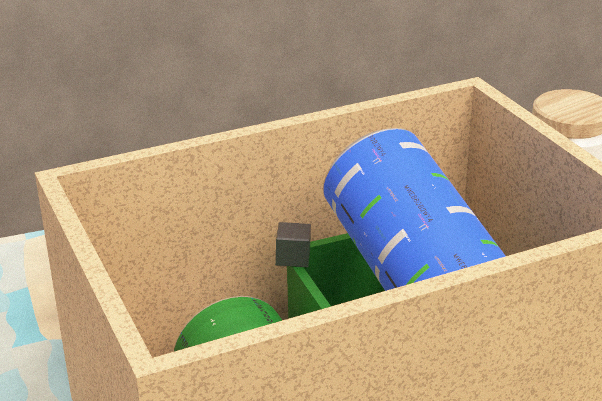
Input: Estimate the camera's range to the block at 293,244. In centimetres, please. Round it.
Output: 66 centimetres.
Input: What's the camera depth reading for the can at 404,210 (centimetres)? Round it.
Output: 59 centimetres.
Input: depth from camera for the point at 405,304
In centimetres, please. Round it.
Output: 51 centimetres.
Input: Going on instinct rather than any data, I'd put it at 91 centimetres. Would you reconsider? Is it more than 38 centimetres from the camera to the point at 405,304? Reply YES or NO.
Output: YES.
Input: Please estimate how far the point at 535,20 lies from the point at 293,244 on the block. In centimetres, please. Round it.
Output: 75 centimetres.
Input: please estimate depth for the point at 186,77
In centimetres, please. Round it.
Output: 119 centimetres.
